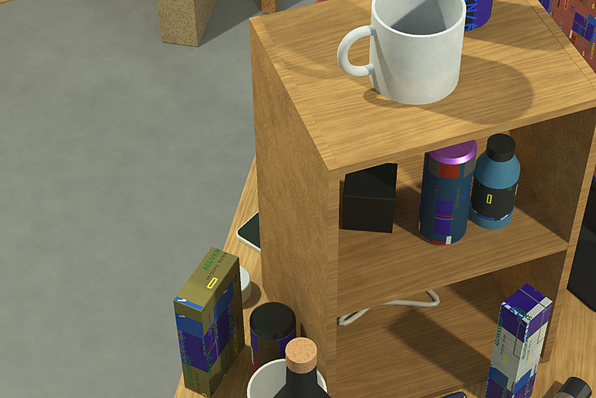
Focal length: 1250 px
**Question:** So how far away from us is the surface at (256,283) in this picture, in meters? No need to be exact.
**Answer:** 1.6 m

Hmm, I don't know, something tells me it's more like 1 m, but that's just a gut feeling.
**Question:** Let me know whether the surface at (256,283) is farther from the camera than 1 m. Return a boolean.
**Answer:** true

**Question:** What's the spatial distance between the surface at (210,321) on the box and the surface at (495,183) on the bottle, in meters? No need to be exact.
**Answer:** 0.4 m

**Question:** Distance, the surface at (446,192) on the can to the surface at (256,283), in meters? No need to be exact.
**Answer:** 0.4 m

